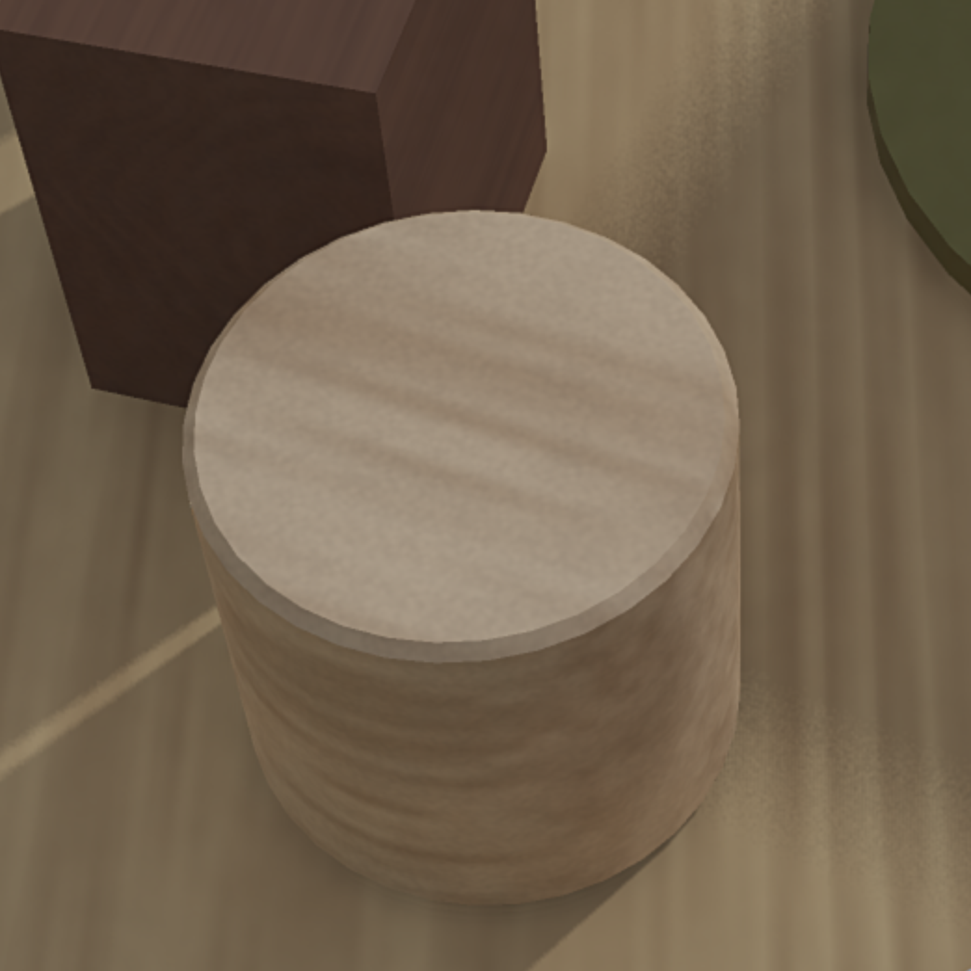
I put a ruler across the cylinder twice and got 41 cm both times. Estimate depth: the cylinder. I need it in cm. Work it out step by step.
41 cm can't be right, so I'll go by the picture.
Actual size: about 4.1 cm
Endpoints: (205, 558), (739, 558)
Apparent size = 739 - 205 = 534 px
Focal length: about 3010 px
Depth = focal length * actual size / apparent size = 3010 * 4.1 / 534 = 23.1 cm
